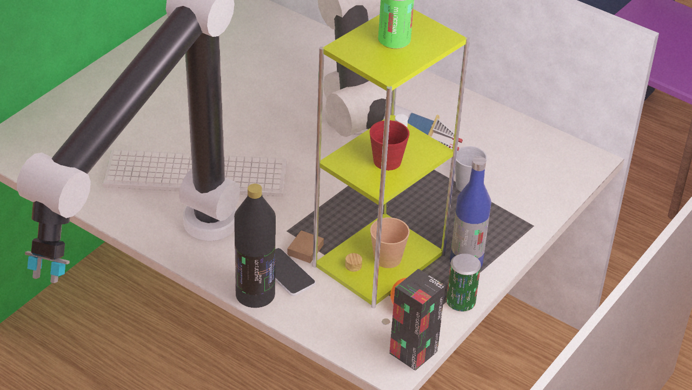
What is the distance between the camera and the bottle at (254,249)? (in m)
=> About 3 meters
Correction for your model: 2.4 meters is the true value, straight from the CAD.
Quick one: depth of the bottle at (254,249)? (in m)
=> 2.4 meters
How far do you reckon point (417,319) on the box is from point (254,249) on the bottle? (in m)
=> About 0.3 meters
